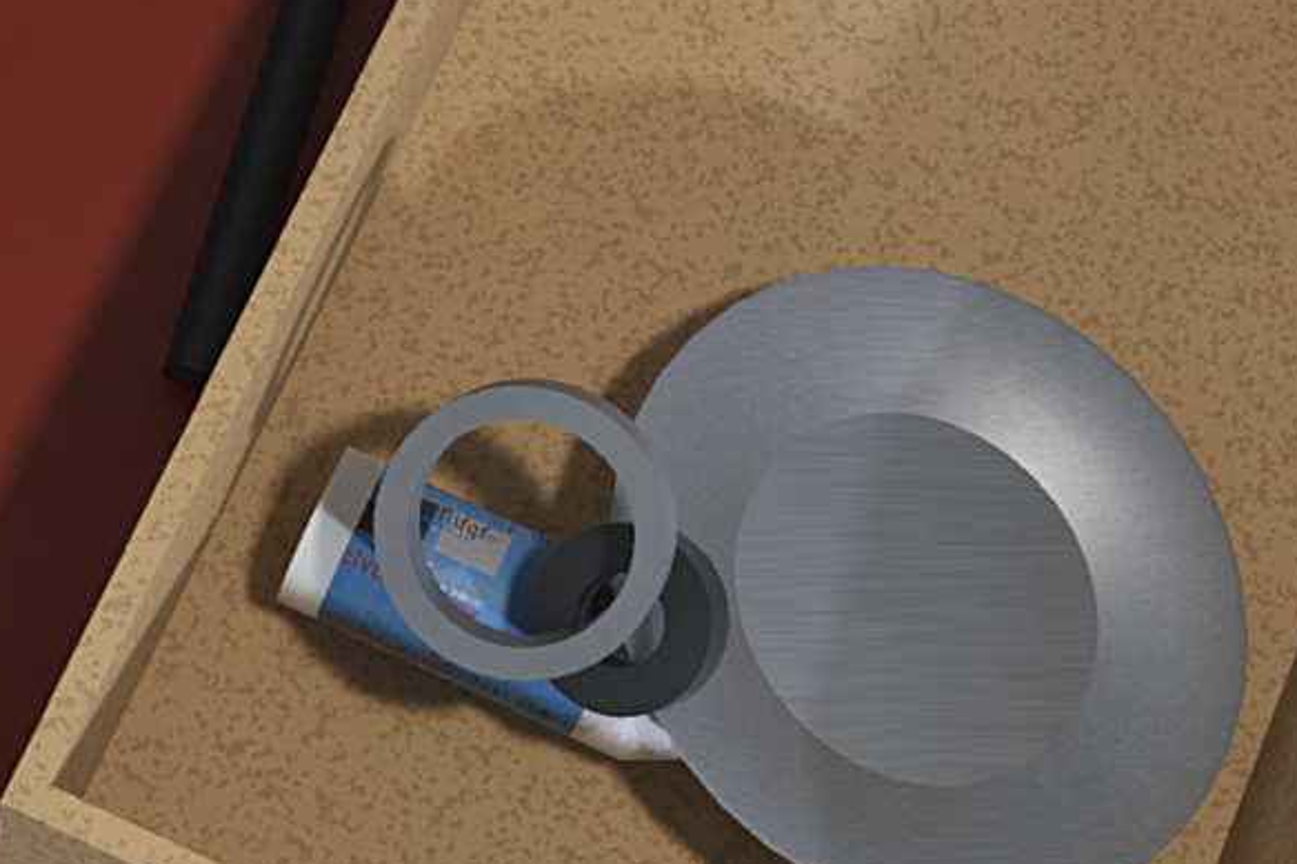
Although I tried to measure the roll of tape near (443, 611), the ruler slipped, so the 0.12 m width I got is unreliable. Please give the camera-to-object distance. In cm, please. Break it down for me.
Physical span ≈ 10.1 cm
Opposite edges: (418, 635), (631, 422)
Apparent span = √((631 − 418)² + (635 − 422)²) = 301 px
Focal length ≈ 3960 px
Depth = focal length × physical span ÷ apparent span = 3960 × 10.1 ÷ 301 = 132.9 cm
